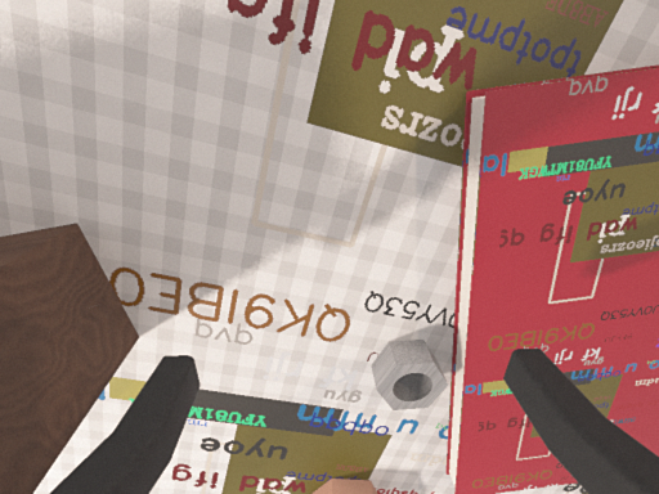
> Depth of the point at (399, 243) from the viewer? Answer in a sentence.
Seen from the camera, the point at (399, 243) lies at a depth of 12cm.
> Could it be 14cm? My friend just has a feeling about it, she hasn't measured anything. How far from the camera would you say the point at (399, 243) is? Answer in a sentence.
Along the camera's viewing axis, the point at (399, 243) is 12cm out.
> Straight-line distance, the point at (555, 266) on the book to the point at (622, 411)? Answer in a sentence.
Between the point at (555, 266) on the book and the point at (622, 411), the distance is 9.4cm.
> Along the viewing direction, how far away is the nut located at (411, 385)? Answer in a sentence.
Relative to the camera, the nut located at (411, 385) sits at a depth of 14.4cm.
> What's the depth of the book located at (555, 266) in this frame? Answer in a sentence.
The distance from the camera to the book located at (555, 266) is 11.3cm.
